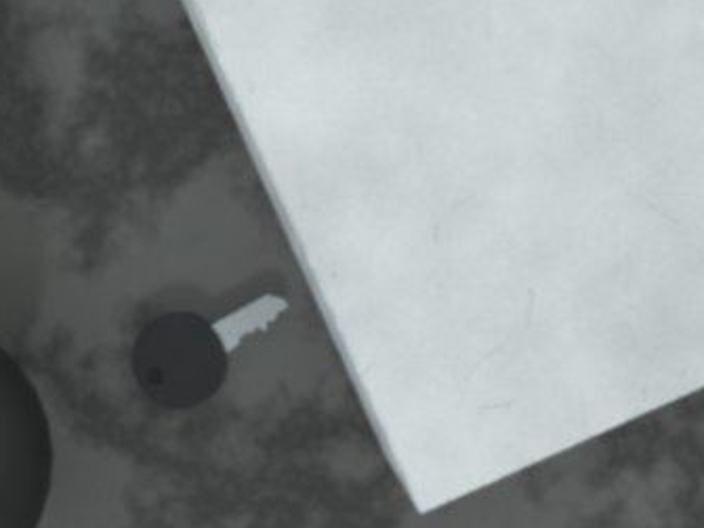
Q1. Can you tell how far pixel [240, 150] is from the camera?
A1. 30.2 centimetres.

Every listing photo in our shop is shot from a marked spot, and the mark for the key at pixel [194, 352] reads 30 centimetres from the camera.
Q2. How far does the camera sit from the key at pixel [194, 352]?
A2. 30 centimetres.

